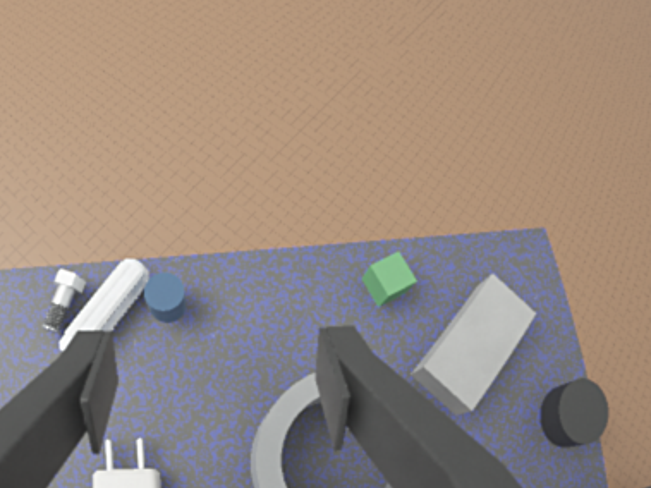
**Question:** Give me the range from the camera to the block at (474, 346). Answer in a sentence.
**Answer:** It's about 32.8 centimetres away.

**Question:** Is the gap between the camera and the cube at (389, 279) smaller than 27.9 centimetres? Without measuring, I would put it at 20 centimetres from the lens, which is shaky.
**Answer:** No.

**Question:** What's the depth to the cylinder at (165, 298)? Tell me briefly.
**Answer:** Somewhere near 30.1 centimetres.

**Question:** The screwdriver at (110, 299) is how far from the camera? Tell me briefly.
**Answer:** 29.9 centimetres or so.

